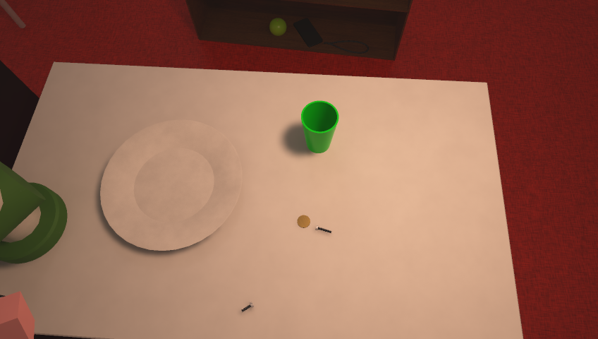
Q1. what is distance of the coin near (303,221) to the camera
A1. 73.9 centimetres

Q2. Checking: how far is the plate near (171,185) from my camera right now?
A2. 77 centimetres

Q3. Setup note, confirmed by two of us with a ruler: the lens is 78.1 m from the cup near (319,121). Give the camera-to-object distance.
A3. That 78.1 m doesn't fit this picture. I'd estimate 78.1 centimetres.

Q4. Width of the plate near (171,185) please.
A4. 25.7 centimetres

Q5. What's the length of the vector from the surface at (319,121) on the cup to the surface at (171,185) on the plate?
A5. 30 centimetres

